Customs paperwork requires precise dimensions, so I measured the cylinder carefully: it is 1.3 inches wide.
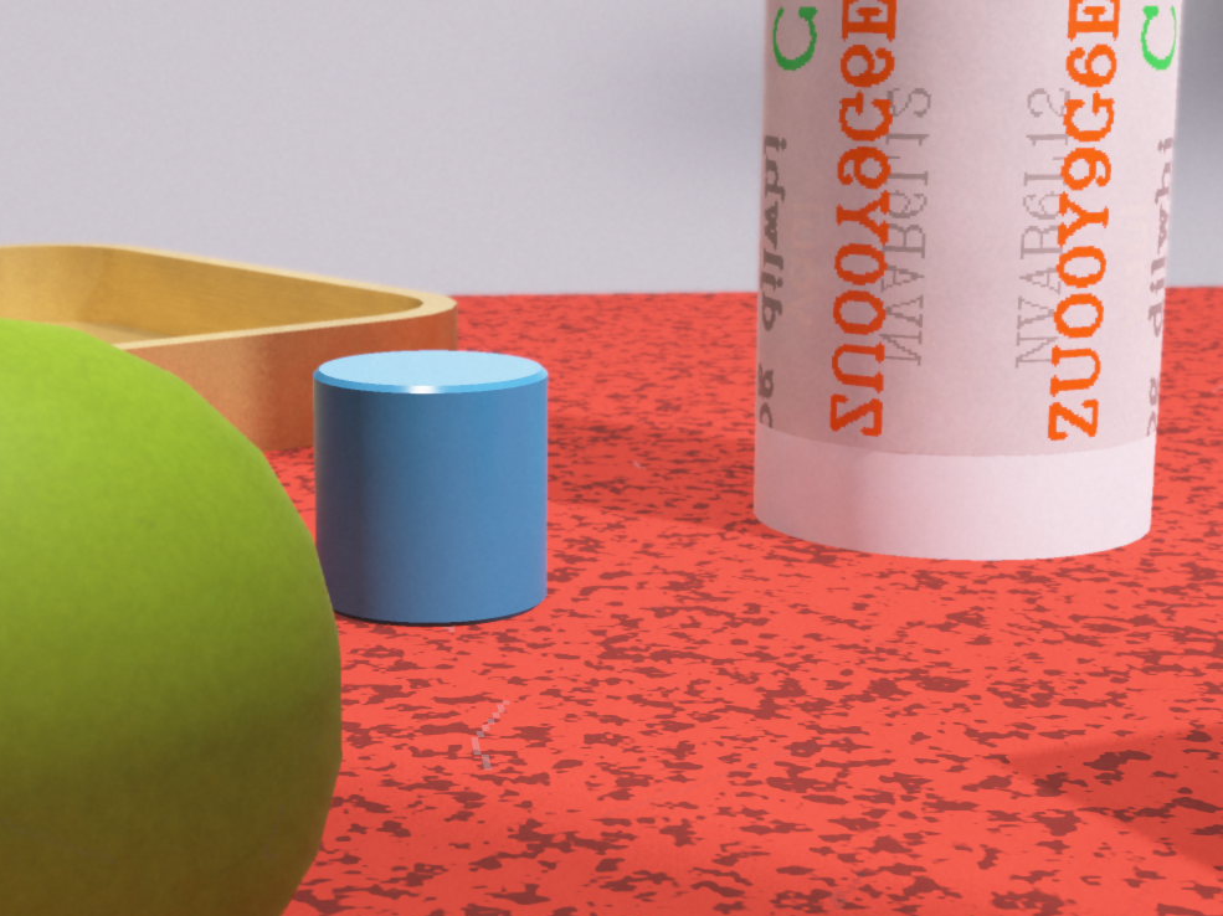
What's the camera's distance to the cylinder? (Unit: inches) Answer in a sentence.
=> The range from the camera to the cylinder is 13 inches.
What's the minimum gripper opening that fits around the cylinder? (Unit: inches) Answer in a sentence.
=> The cylinder has a width of 1.3 inches.
